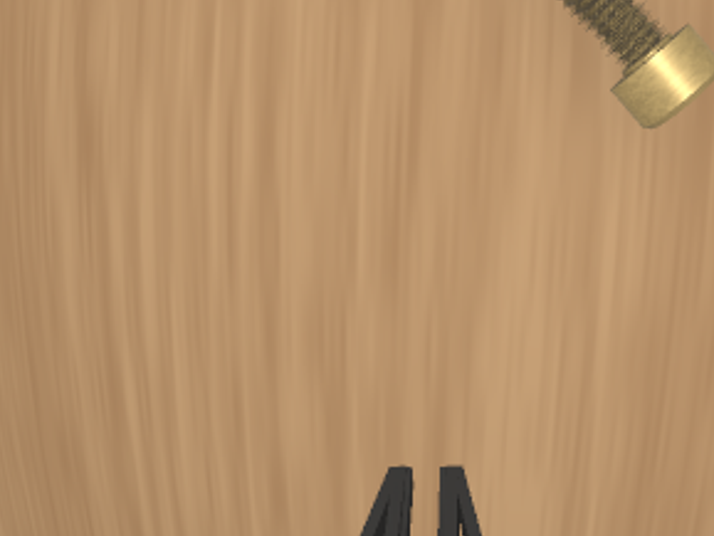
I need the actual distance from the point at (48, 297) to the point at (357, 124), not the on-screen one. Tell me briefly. About 14.2cm apart.
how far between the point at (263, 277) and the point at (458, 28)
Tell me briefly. The distance is about 10.6cm.
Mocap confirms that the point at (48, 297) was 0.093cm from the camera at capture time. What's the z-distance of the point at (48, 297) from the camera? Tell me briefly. I think there's been a mix-up: it looks like 28.5cm, not 0.093cm.
